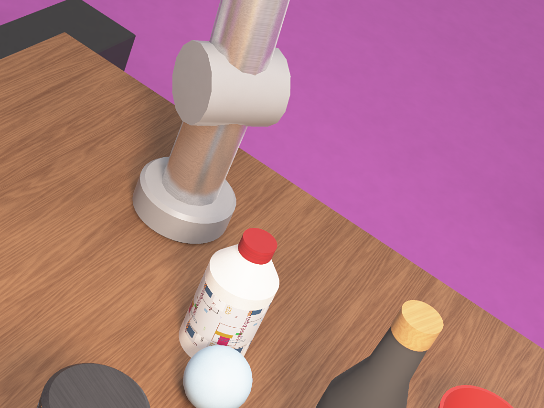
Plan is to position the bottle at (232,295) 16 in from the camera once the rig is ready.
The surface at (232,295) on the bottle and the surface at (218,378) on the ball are 3 in apart.
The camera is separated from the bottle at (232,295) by 33 in.
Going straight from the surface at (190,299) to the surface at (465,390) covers 10 in.
